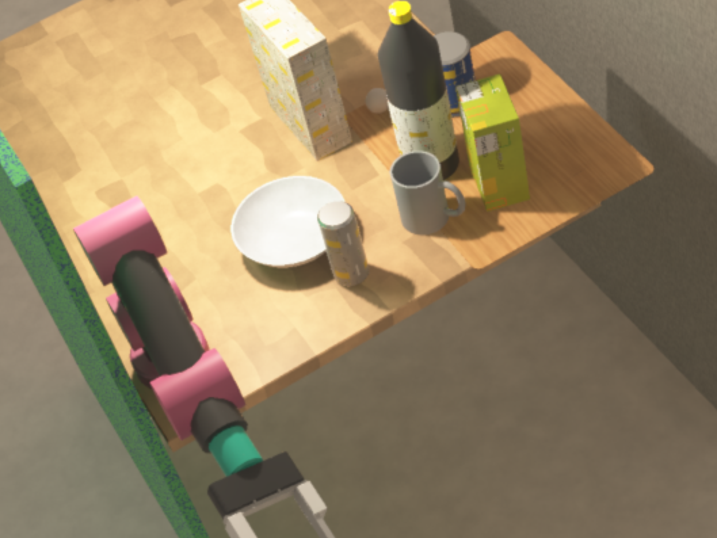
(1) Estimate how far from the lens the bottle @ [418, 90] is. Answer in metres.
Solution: The depth is 2.19 meters.
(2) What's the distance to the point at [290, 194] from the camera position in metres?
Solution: The depth is 2.34 meters.
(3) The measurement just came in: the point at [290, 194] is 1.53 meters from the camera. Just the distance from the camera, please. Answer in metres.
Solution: 1.53 meters.
